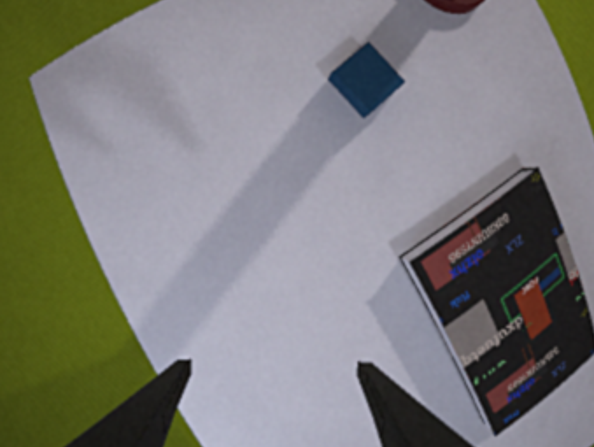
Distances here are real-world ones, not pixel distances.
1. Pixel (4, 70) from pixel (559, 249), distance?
approx. 159.3 centimetres
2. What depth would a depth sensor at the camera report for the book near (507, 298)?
approx. 33.7 centimetres
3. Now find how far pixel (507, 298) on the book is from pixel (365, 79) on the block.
approx. 24 centimetres
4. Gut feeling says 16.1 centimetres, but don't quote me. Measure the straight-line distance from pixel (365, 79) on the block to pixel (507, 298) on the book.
approx. 24 centimetres
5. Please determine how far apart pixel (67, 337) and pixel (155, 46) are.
approx. 120.2 centimetres
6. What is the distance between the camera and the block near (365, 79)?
approx. 31.3 centimetres
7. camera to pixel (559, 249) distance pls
approx. 33.7 centimetres
